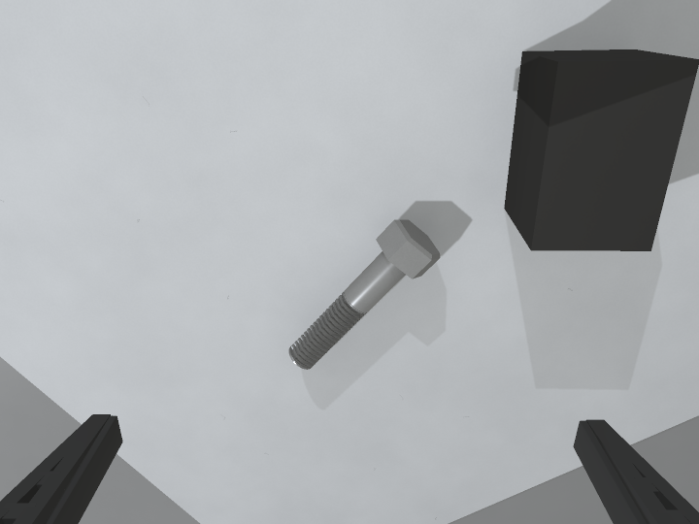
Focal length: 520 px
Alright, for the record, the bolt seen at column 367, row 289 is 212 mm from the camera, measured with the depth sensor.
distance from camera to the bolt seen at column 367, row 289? Using the given value, 212 mm.
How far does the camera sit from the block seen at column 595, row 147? 159 mm.
